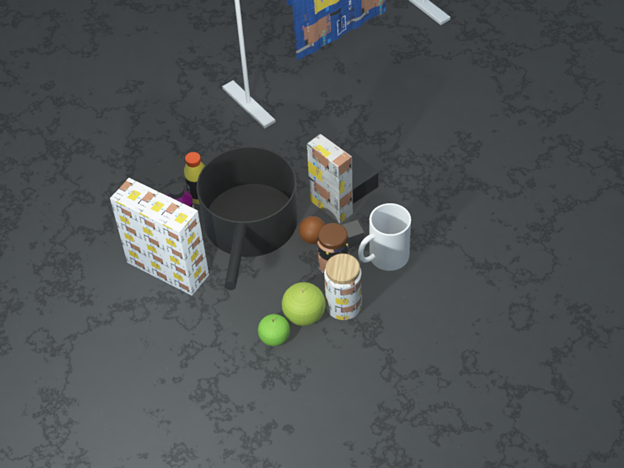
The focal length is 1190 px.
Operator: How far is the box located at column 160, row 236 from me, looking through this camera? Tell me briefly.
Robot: Estimated at 2.24 m.
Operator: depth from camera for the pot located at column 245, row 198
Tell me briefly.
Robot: Around 2.49 m.
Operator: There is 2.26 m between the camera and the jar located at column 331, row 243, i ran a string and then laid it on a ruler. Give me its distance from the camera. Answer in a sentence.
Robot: No need to estimate: it's 2.26 m.
